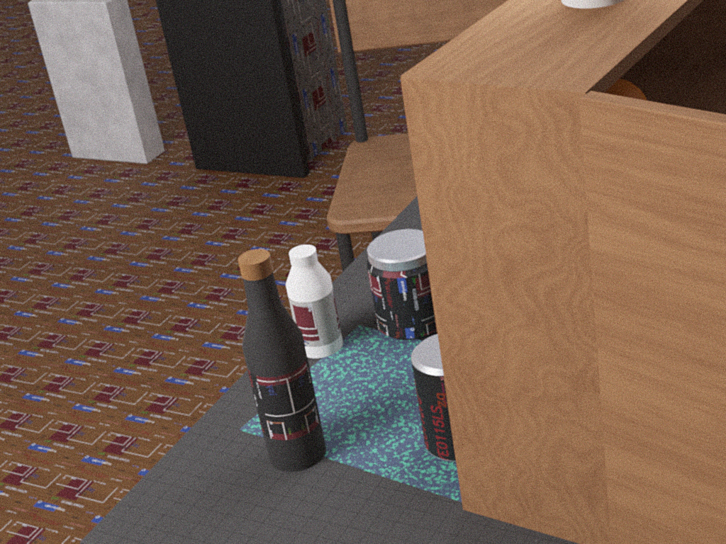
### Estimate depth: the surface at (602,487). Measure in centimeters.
~102.9cm

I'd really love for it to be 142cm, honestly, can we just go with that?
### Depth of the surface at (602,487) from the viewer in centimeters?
~102.9cm

